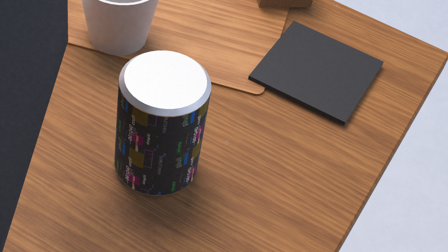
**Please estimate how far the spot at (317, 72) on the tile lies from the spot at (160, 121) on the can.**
25.2 centimeters.

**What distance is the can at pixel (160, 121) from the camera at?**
59.8 centimeters.

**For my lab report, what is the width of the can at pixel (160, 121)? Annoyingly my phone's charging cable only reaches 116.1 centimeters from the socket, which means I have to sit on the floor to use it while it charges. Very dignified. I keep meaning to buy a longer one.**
7.2 centimeters.

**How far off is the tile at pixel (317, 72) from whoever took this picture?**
79.7 centimeters.

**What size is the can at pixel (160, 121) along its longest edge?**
12.6 centimeters.

